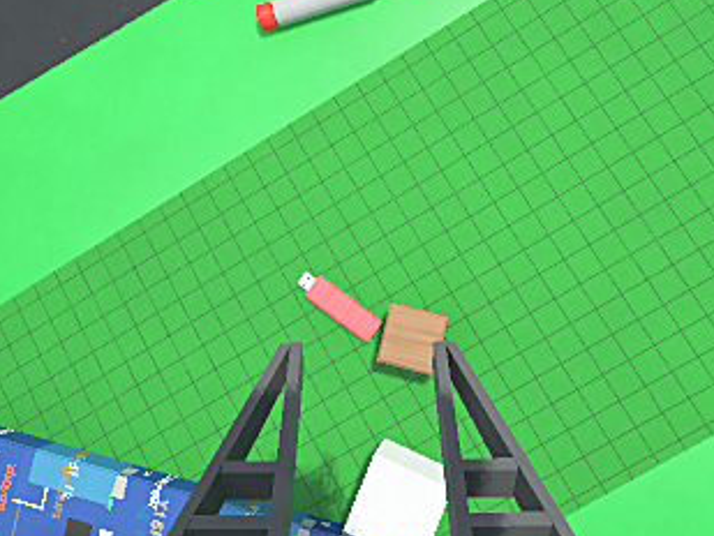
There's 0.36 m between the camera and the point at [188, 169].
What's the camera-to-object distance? 0.36 m
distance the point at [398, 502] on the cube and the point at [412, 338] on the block 0.07 m
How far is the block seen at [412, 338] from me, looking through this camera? 0.306 m
